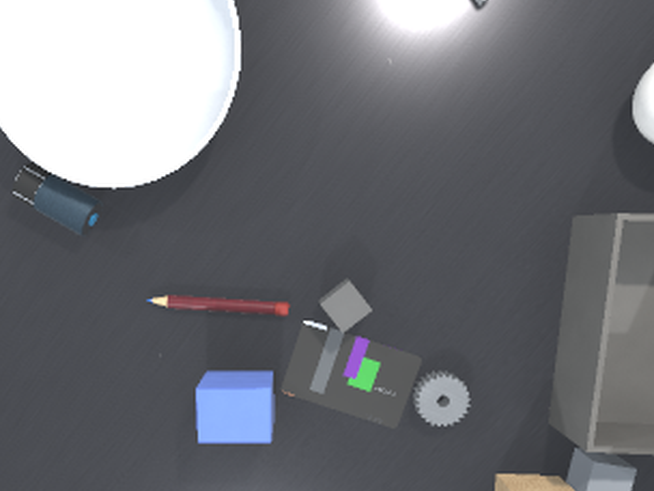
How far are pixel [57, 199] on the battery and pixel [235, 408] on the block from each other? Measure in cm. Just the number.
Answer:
17.3
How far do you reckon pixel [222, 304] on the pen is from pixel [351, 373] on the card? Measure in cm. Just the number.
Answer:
10.1
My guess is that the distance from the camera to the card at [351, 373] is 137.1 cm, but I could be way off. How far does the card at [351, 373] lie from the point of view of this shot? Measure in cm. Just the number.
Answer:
42.5
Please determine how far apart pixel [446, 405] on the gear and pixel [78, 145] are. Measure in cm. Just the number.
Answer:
29.5
